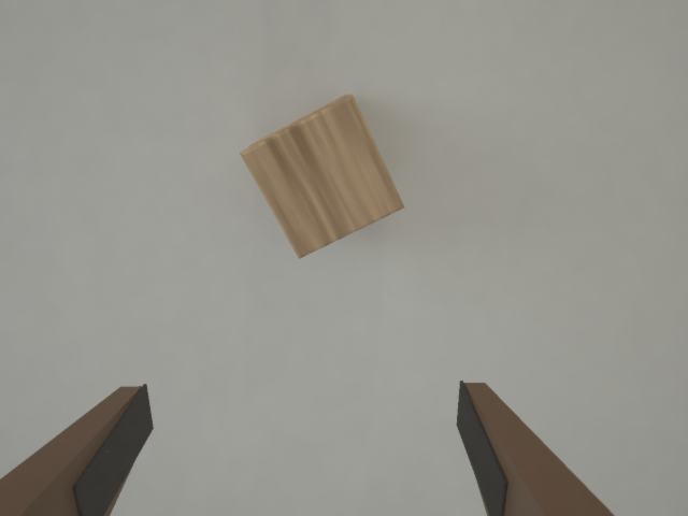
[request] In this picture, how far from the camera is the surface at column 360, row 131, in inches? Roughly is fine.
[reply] 7
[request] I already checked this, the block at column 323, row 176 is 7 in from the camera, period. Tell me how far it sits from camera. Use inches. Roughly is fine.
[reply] 7
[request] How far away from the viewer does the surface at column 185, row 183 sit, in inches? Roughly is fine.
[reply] 9
